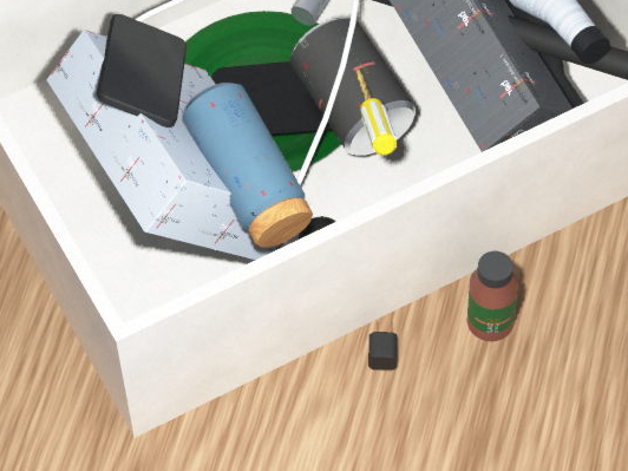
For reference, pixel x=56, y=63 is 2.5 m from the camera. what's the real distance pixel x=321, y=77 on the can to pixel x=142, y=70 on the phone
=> around 0.2 m
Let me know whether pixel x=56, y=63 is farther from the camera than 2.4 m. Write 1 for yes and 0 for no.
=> 1
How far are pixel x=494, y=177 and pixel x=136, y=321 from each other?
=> around 0.4 m
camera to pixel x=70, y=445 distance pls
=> around 2.3 m
